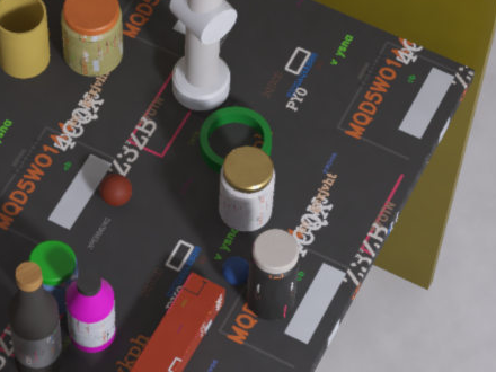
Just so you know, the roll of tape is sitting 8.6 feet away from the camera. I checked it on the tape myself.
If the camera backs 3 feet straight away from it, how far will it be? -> 11.6 feet
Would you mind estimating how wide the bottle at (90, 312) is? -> roughly 0.2 feet
